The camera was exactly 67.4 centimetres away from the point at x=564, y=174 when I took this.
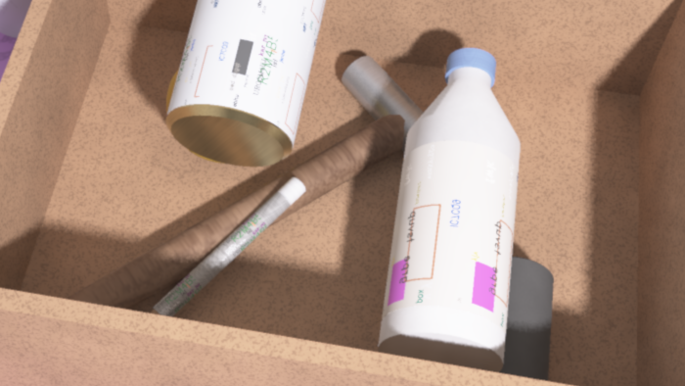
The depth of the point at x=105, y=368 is 53.4 centimetres.
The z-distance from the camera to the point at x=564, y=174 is 67.4 centimetres.
